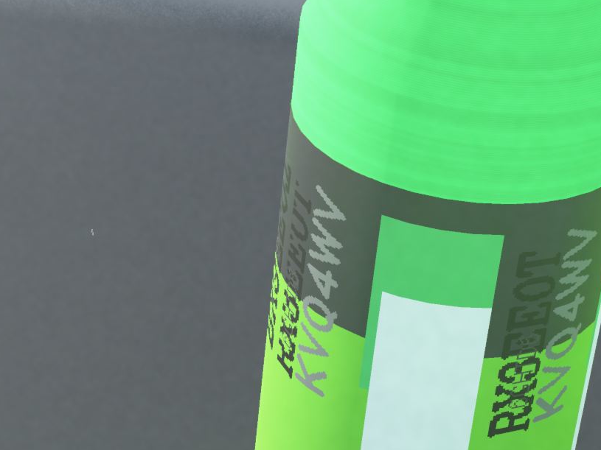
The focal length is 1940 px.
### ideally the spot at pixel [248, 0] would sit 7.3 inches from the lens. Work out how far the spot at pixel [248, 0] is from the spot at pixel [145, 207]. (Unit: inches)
6.1 inches

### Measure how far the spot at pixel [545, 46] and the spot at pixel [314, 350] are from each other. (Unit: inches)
3 inches

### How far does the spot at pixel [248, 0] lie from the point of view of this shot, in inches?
26.9 inches

